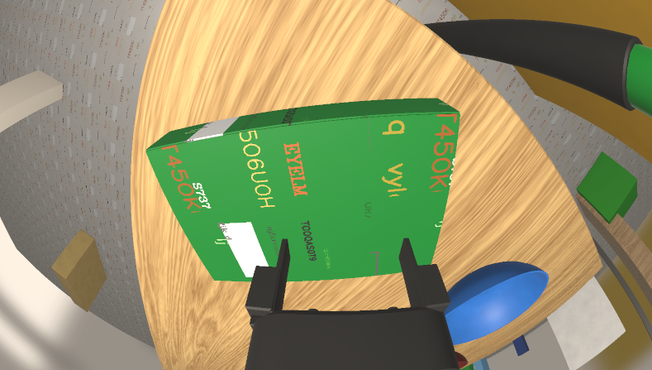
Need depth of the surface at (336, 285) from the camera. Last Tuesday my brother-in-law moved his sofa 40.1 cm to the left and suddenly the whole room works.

26.1 cm

